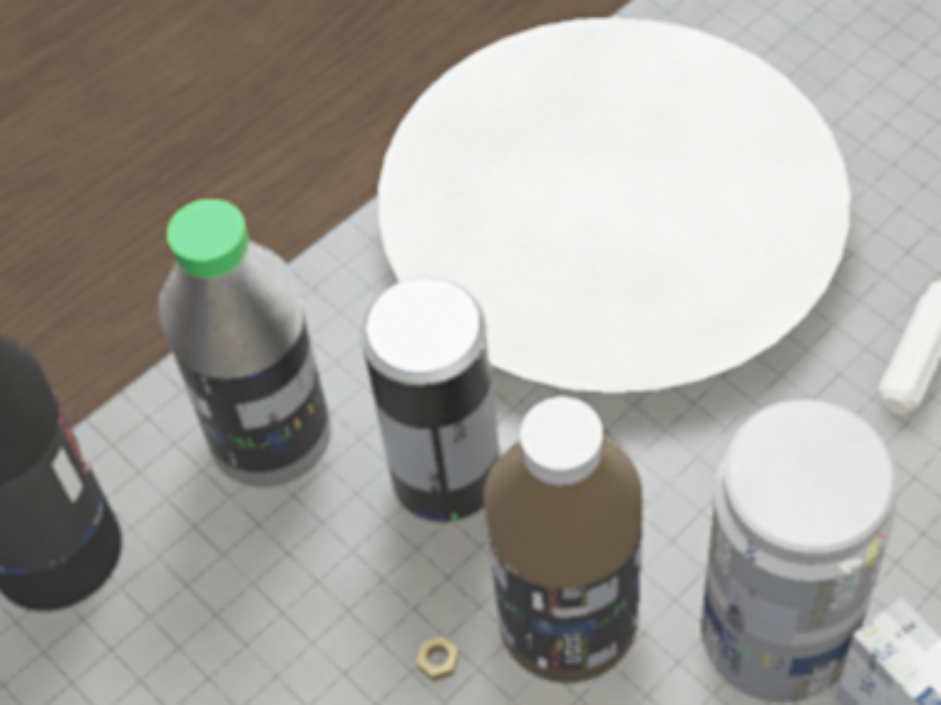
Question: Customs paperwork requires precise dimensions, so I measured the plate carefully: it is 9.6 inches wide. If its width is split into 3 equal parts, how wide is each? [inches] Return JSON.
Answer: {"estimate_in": 3.2}

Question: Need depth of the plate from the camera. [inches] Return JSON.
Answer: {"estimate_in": 35.7}

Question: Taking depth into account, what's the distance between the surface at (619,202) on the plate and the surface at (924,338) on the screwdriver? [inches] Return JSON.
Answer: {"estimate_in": 7.1}

